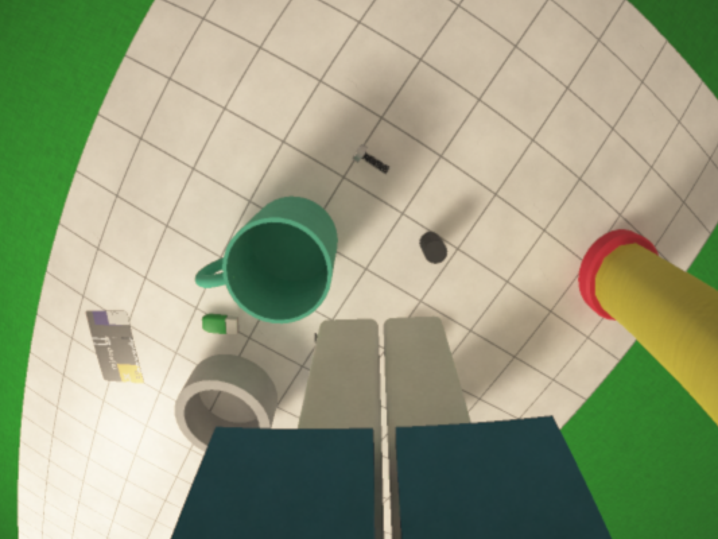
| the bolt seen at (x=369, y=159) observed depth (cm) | 35.4 |
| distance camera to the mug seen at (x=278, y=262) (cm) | 38.9 |
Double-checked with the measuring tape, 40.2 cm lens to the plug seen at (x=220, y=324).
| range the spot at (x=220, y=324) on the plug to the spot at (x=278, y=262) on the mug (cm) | 8.3 |
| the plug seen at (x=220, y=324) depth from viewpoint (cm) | 40.2 |
